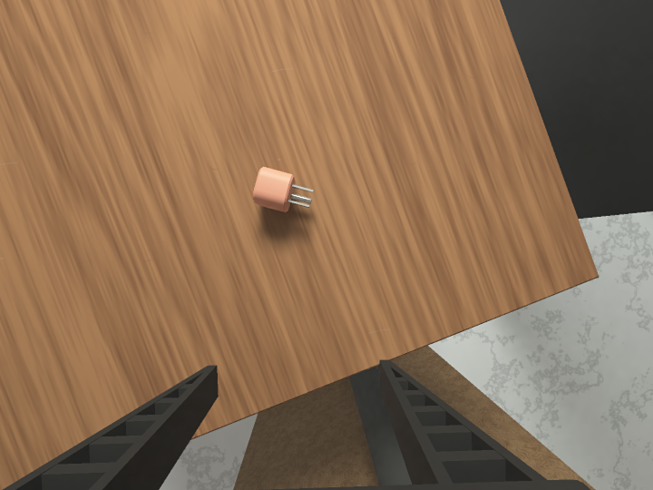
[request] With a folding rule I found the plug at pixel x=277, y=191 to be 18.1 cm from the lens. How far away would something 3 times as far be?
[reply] 54.3 cm
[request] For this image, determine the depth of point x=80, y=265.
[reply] 20.2 cm
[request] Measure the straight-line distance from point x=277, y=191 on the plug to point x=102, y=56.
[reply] 16.2 cm
